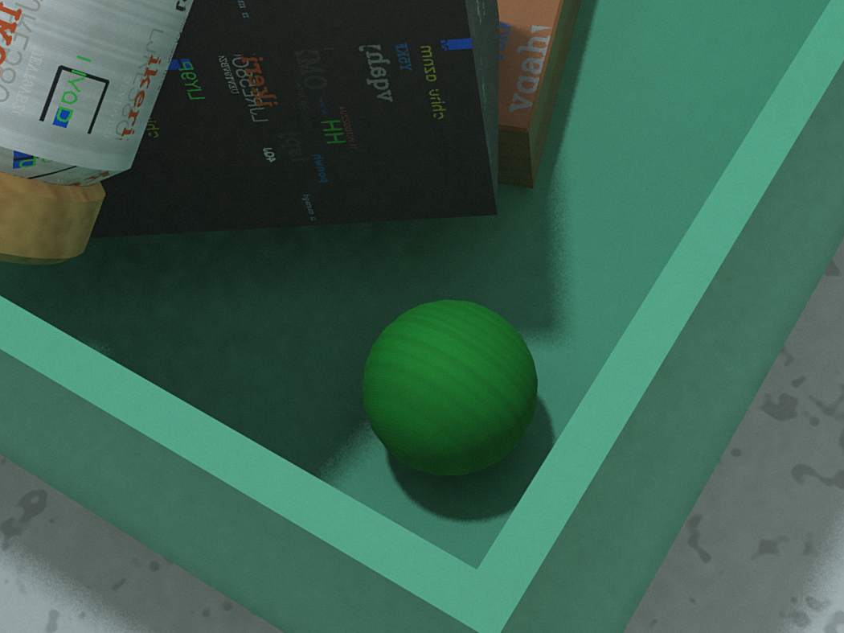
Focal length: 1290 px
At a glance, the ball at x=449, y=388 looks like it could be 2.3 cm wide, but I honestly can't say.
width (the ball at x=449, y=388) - 3.9 cm
